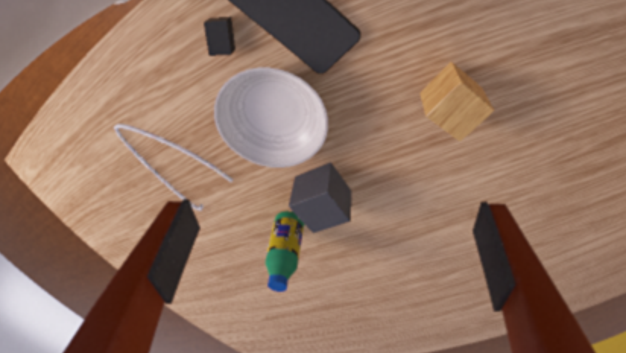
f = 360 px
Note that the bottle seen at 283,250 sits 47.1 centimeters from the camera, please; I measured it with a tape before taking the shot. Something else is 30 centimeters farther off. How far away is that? 77.1 centimeters.
